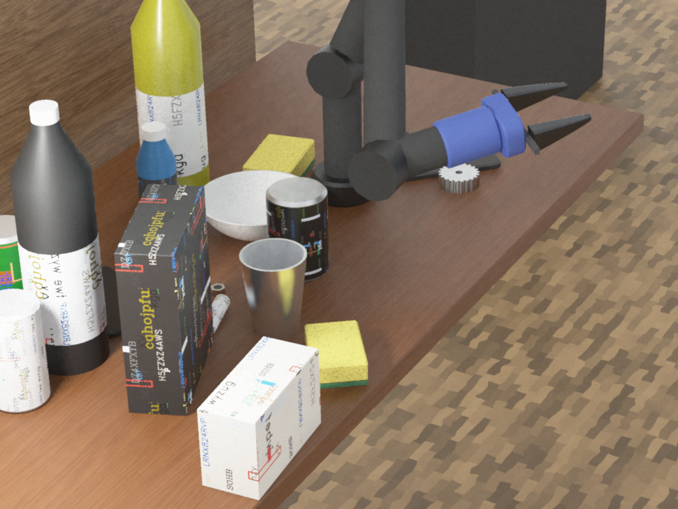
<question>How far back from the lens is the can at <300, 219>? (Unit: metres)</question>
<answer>About 2.17 metres</answer>
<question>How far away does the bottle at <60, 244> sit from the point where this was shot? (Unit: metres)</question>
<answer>About 1.97 metres</answer>
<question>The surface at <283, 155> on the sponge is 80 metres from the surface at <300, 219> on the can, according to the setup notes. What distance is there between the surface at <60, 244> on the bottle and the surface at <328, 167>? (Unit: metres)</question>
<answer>About 0.51 metres</answer>
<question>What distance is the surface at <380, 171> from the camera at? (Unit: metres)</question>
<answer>About 2.13 metres</answer>
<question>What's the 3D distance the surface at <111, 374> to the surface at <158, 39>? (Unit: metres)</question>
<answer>About 0.47 metres</answer>
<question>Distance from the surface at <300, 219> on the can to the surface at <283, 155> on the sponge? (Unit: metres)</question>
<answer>About 0.29 metres, going by the photo. Is 80 metres a typo?</answer>
